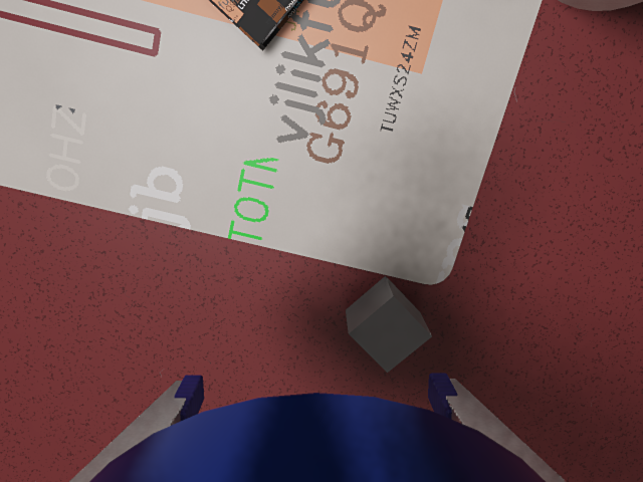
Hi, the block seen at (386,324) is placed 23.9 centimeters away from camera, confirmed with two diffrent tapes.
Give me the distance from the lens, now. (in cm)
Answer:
23.9 centimetres
